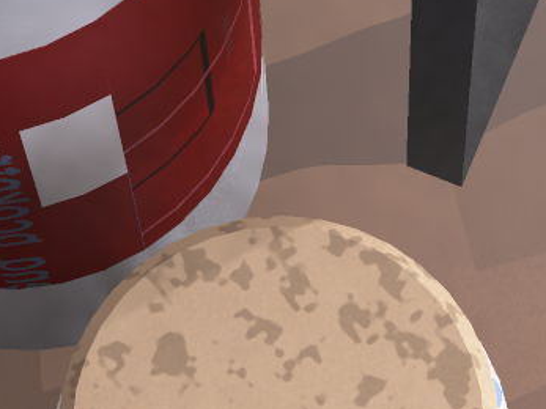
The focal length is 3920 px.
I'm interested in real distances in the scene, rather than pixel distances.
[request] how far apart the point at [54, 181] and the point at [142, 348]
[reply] 4.3 cm
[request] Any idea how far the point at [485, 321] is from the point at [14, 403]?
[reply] 7.6 cm
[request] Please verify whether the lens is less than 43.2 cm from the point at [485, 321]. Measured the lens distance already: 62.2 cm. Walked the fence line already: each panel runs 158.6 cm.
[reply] No
